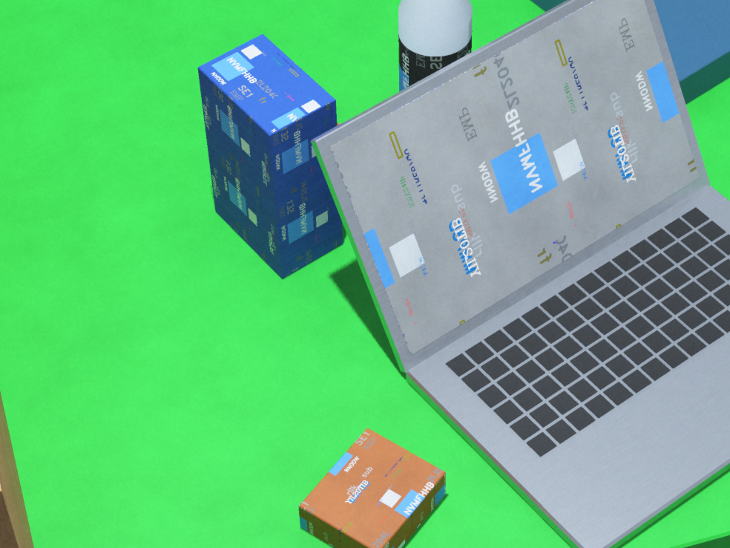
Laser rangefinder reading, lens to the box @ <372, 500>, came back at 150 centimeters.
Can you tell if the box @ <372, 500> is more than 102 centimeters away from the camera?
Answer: yes
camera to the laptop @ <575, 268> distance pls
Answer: 168 centimeters
